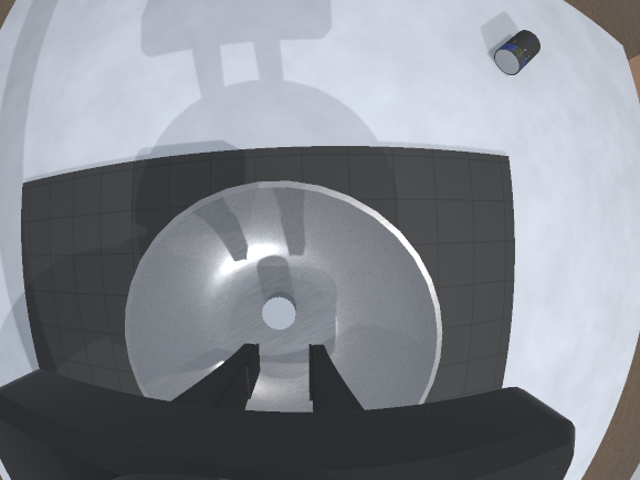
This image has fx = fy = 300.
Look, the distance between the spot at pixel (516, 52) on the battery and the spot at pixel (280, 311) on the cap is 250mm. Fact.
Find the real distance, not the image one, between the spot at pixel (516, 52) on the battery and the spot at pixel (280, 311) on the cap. 250mm.
